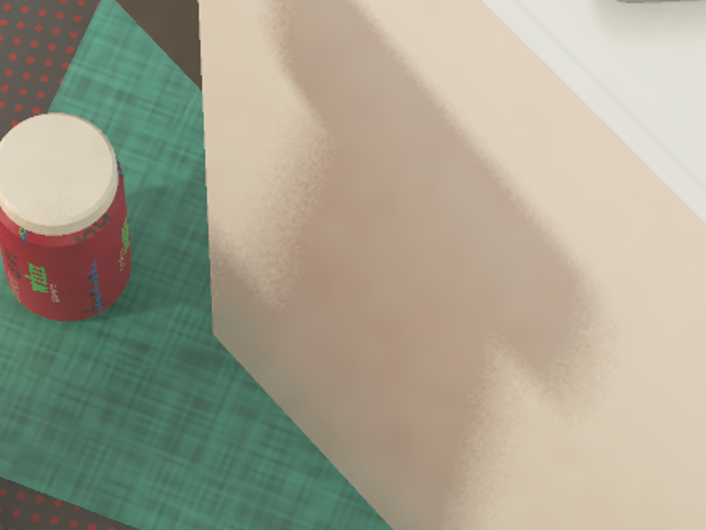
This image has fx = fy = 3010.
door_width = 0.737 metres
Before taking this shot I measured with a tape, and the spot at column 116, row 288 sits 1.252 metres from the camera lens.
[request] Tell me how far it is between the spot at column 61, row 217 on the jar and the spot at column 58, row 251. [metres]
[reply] 0.022 metres
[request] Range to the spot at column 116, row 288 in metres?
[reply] It's 1.252 metres away.
